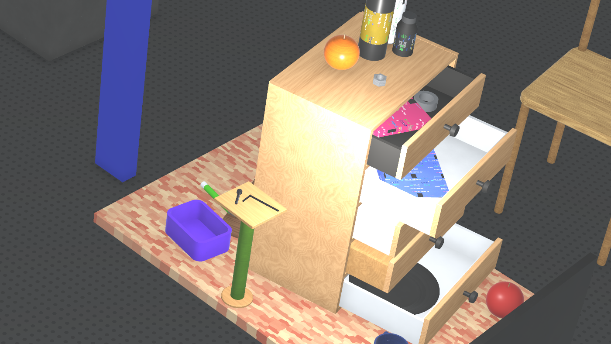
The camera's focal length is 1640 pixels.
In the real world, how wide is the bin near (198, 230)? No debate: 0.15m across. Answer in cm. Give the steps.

Physical span ≈ 15.0 cm, as given
No estimate is needed, so the answer is 15.0 cm.
